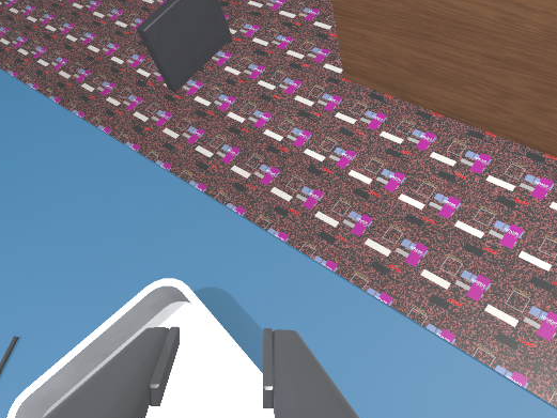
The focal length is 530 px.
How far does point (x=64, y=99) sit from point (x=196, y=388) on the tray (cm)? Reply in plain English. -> ~188 cm
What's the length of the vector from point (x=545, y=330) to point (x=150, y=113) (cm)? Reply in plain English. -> Approximately 139.9 cm.
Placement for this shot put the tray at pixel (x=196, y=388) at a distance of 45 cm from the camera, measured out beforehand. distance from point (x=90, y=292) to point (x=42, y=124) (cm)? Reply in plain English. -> 27.9 cm
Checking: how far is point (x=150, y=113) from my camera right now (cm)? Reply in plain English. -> Depth: 196.7 cm.
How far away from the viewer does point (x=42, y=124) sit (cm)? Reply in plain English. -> 68.6 cm from the camera.
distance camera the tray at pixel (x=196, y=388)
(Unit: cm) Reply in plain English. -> 45 cm from the camera.
